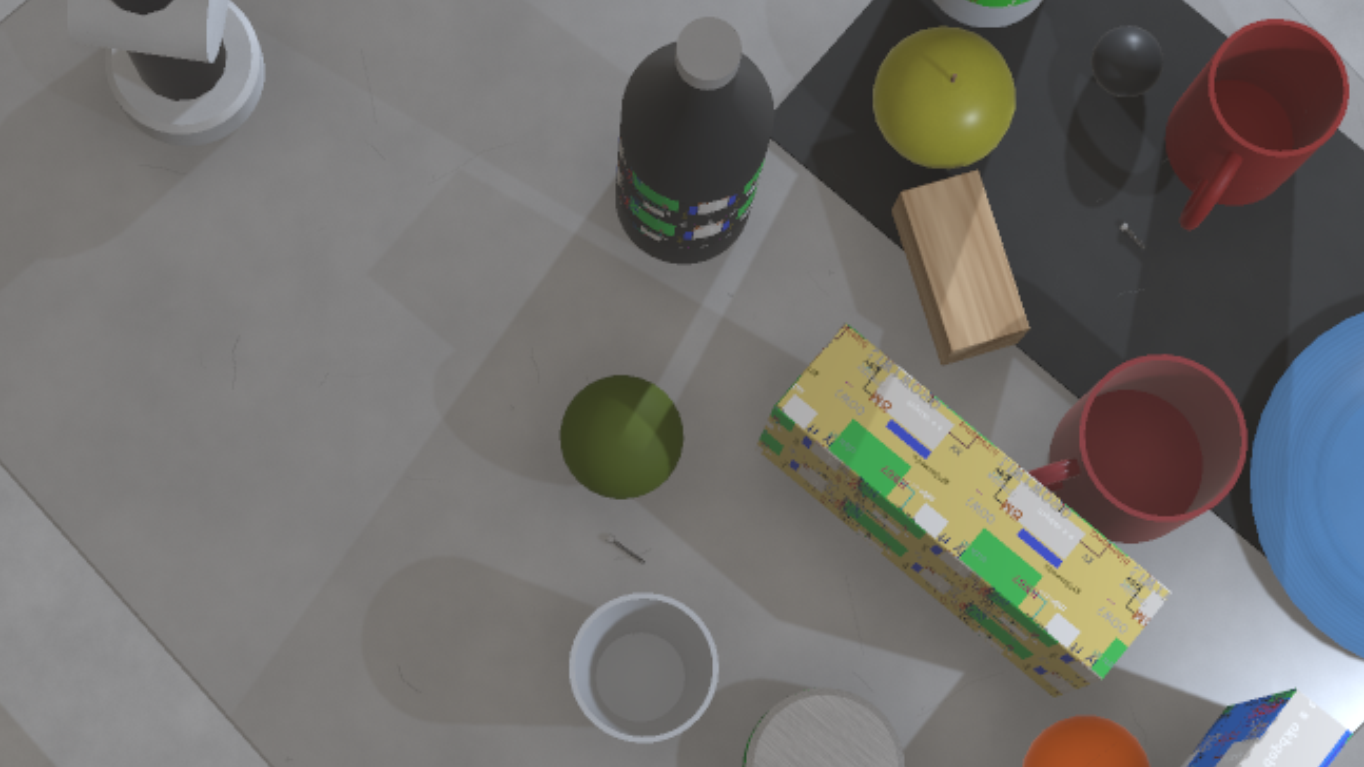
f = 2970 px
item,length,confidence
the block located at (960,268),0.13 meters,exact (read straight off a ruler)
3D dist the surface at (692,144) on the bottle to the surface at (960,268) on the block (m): 0.31
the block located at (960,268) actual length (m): 0.13
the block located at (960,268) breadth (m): 0.07
